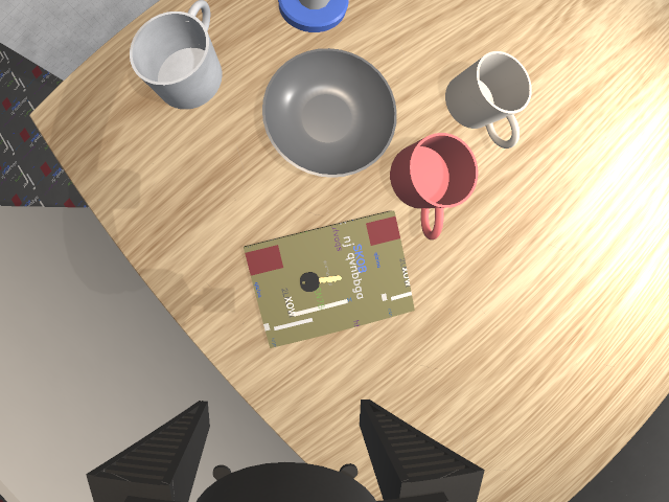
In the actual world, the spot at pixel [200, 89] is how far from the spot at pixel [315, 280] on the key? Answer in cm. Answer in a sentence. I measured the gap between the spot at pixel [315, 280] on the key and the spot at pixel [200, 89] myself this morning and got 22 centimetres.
Measured point to point, the spot at pixel [315, 280] on the key and the spot at pixel [200, 89] are 22 cm apart.

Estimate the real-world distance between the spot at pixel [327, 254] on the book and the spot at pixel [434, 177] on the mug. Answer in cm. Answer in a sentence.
A straight line from the spot at pixel [327, 254] on the book to the spot at pixel [434, 177] on the mug would be 14.5 cm long.

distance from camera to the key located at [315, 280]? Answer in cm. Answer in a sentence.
Seen from the camera, the key located at [315, 280] lies at a depth of 40.2 cm.

